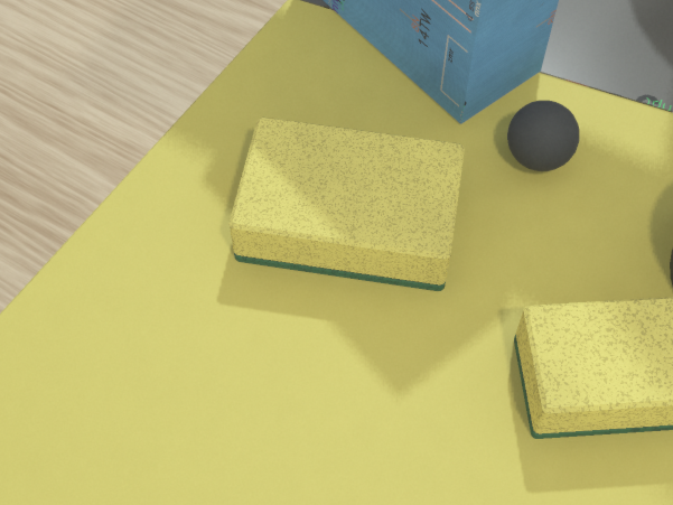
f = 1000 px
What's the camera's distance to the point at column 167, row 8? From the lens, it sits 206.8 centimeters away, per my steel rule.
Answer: 206.8 centimeters
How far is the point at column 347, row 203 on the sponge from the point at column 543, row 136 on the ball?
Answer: 15.2 centimeters
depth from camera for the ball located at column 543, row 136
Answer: 71.4 centimeters
